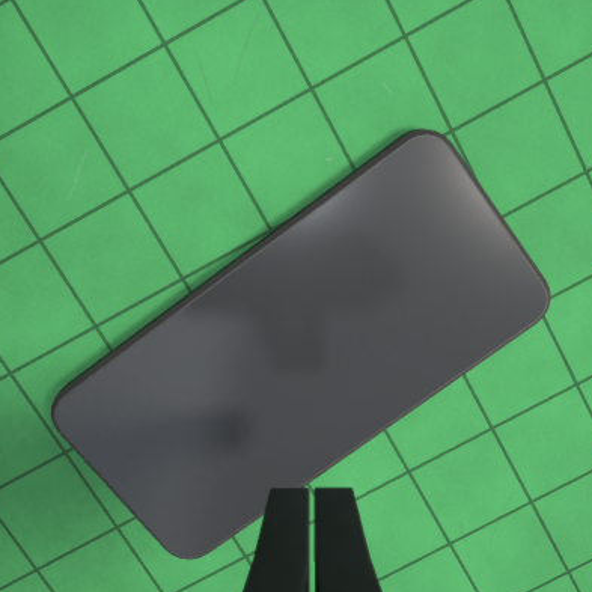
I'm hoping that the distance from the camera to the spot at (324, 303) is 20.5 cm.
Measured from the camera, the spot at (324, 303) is 20.7 cm away.
